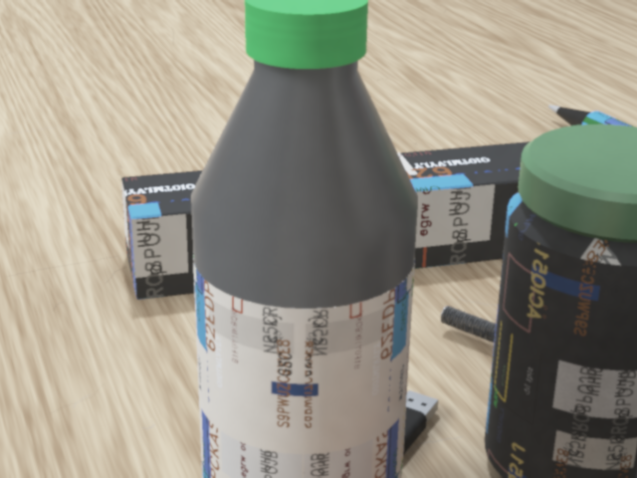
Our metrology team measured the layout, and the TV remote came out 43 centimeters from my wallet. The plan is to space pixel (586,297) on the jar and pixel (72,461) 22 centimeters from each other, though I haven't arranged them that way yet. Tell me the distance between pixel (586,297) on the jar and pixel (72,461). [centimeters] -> 18.3 cm
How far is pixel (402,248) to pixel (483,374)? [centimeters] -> 16.6 cm
